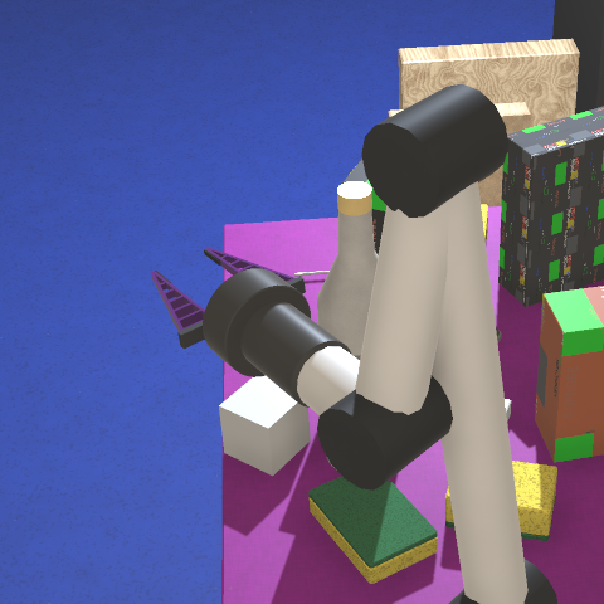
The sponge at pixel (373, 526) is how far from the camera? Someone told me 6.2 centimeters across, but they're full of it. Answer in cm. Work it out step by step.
Actual size ≈ 7.6 cm
Edge pixels: (340, 548), (403, 495)
Size in pixels = √((403 - 340)² + (548 - 495)²) = 82 px
Focal length ≈ 1300 px
Depth = focal length · actual size / size in pixels = 1300 · 7.6 / 82 = 120.5 cm
